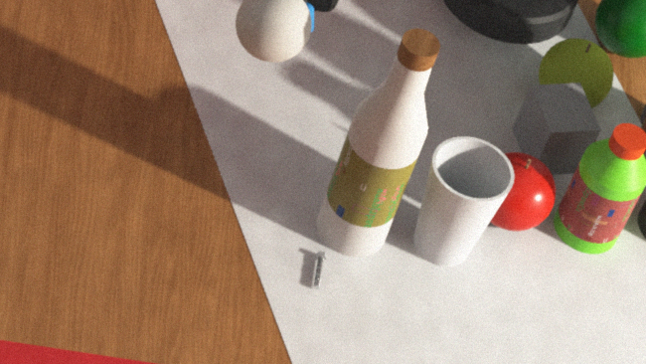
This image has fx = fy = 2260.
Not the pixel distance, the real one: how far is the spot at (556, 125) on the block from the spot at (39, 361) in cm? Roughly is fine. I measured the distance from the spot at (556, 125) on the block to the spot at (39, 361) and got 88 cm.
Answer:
88 cm.
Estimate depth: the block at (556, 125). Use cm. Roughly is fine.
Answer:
About 196 cm.
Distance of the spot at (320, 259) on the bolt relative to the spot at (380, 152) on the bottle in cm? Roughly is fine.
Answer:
About 13 cm.
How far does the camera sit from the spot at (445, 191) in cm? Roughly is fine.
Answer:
About 183 cm.
